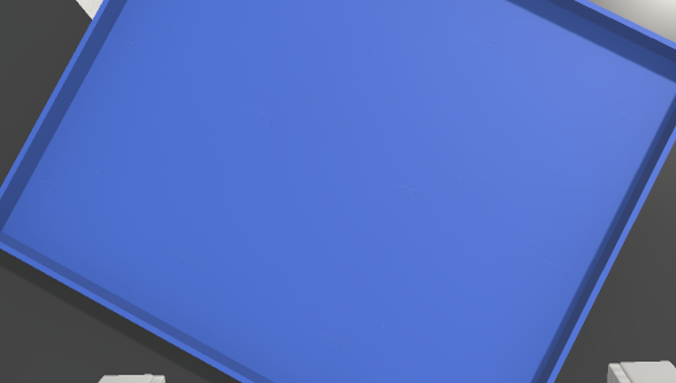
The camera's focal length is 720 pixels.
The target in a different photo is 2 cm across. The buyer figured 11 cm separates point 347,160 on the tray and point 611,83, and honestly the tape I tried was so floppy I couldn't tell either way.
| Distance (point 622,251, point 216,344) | 19.6 cm |
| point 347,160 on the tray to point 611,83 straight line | 13 cm |
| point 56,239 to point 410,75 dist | 18.8 cm |
